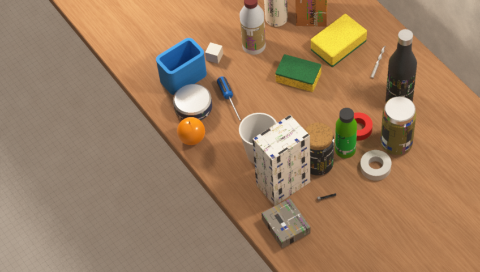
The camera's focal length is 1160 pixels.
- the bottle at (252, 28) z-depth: 2.59 metres
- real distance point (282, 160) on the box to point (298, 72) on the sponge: 0.33 metres
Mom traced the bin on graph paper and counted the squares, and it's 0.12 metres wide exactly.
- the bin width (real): 0.12 metres
